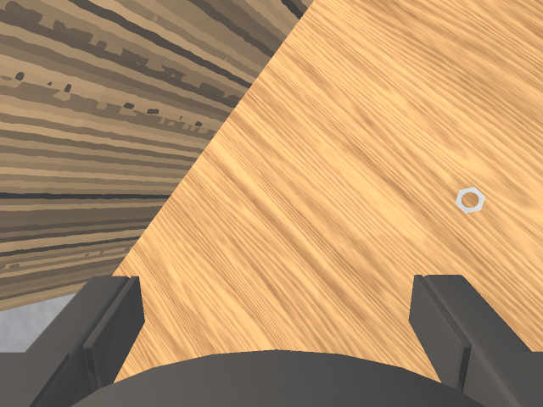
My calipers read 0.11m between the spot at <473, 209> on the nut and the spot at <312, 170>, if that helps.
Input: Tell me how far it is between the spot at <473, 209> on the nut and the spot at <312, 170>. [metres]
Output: 0.11m.
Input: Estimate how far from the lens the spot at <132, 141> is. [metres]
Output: ~0.877m.
